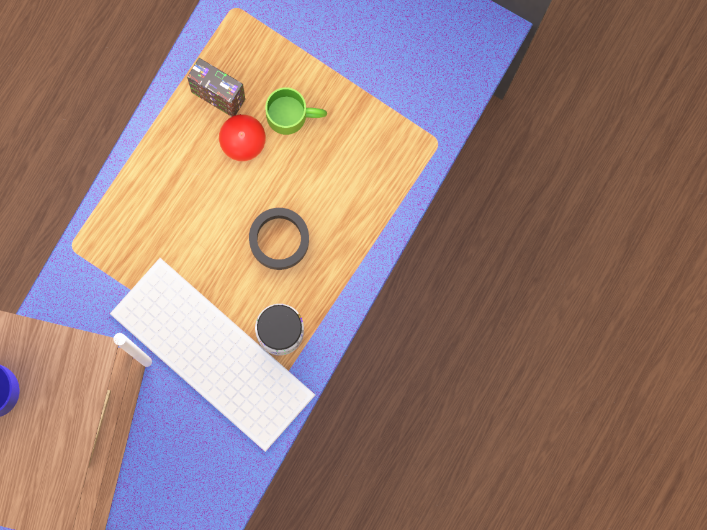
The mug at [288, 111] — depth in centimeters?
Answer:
About 442 cm.
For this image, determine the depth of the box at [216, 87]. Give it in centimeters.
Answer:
About 425 cm.
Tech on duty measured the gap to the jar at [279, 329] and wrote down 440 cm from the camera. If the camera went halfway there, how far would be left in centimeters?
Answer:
220 cm.
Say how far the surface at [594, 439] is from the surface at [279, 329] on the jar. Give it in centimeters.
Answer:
About 119 cm.
